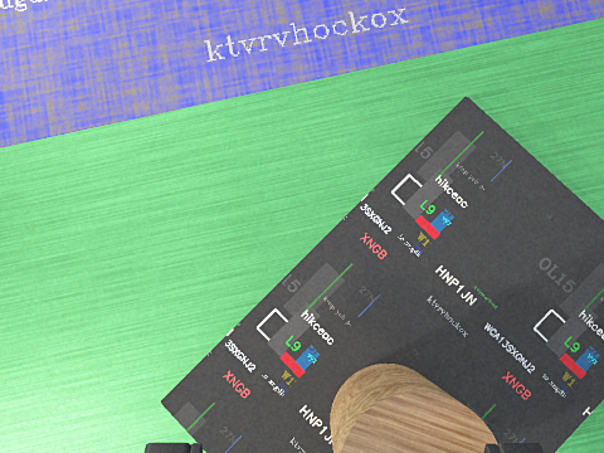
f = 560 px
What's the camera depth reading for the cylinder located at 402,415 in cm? 15 centimeters
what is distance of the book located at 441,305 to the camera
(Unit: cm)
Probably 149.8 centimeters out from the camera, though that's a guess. 22 centimeters
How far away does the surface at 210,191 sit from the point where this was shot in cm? 23.8 centimeters
